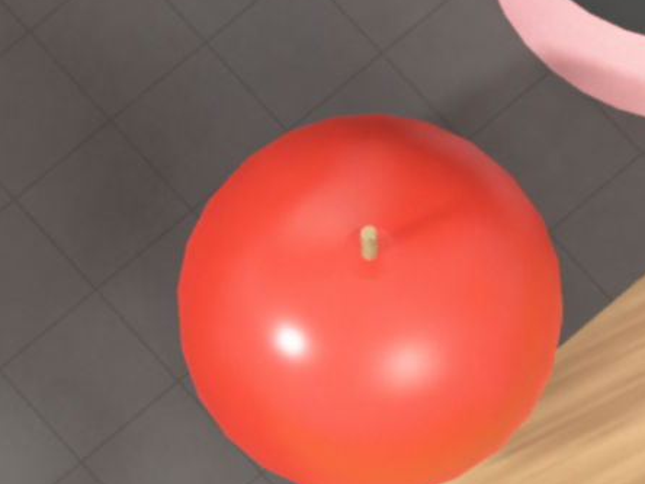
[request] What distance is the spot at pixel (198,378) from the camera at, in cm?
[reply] 102.9 cm
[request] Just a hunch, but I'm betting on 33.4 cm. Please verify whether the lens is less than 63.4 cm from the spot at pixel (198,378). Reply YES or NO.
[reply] NO
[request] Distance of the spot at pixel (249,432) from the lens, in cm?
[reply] 102.4 cm
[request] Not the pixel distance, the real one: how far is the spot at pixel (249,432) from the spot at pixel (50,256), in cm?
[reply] 6.6 cm
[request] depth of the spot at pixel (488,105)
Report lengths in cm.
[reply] 107.9 cm
